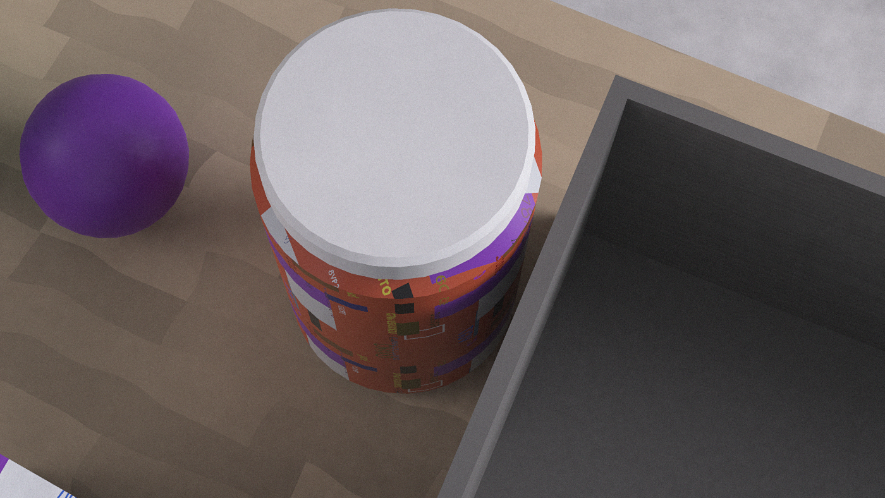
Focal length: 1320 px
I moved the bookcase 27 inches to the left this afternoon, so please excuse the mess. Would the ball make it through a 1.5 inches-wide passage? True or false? False
